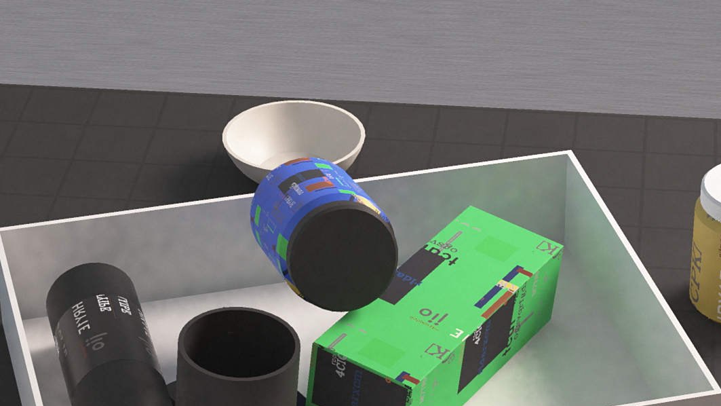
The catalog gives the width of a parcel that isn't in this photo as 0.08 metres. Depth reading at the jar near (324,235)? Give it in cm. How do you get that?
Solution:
Actual size: about 7.3 cm
Opposite edges: (281, 274), (366, 194)
Size in the image = sqrt((366 - 281)^2 + (274 - 194)^2) = 117 px
Focal length: about 2630 px
Distance from the camera = focal length * actual size / size in the image = 2630 * 7.3 / 117 = 164.1 cm
